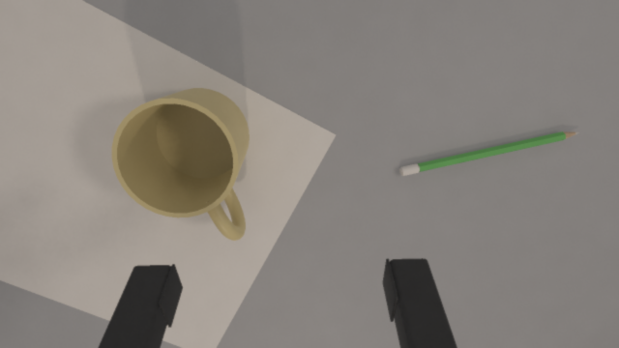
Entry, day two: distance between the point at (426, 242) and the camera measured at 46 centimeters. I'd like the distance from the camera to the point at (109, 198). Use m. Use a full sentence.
The point at (109, 198) has a depth from the camera of 0.418 m.

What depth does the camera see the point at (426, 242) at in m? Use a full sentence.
The point at (426, 242) has a depth from the camera of 0.46 m.

